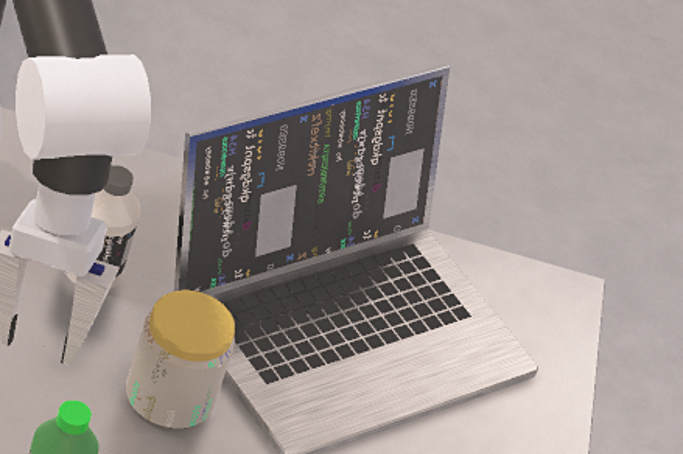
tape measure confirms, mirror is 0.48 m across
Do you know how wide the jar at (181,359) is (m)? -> Roughly 0.09 m.
